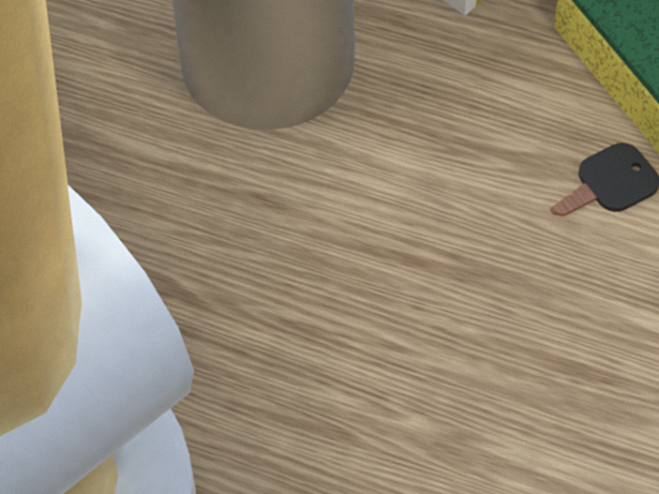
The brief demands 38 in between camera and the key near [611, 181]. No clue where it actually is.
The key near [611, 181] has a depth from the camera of 28.7 in.
